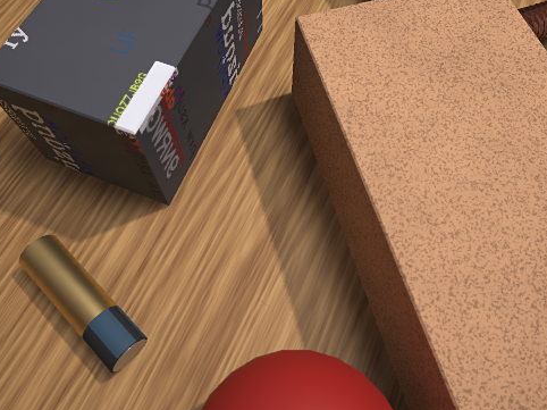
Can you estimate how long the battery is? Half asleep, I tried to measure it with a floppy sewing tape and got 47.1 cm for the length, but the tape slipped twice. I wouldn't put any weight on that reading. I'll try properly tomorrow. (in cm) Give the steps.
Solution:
Depth: about 21.1 cm
Opposite edges: (33, 242), (132, 359)
Size in the image = sqrt((132 - 33)^2 + (359 - 242)^2) = 153 px
Focal length: about 500 px
True size = depth * size in the image / focal length = 21.1 * 153 / 500 = 6.5 cm
